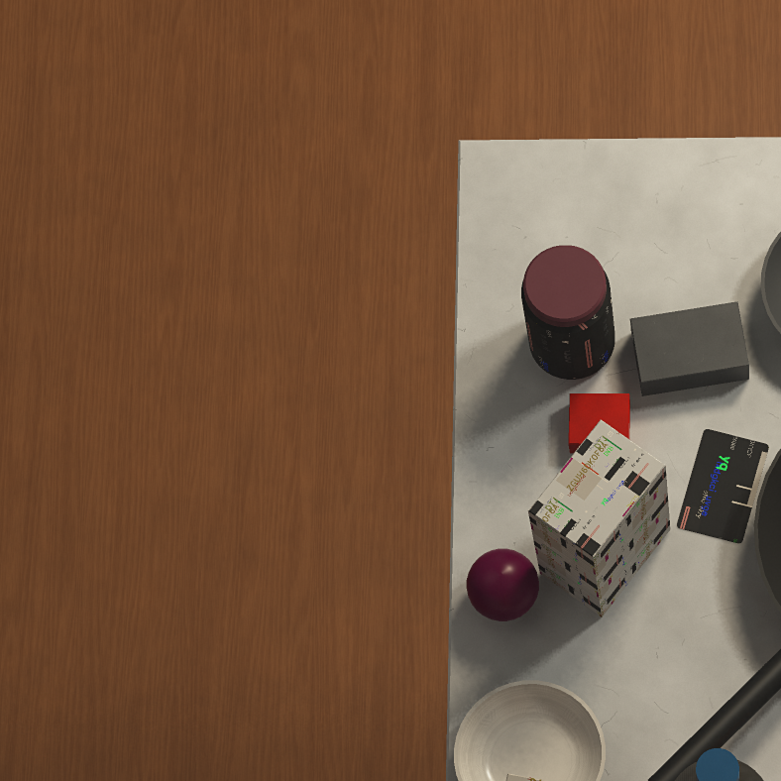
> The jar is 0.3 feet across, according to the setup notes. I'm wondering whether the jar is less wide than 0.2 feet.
Nope.
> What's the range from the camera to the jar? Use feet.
12.6
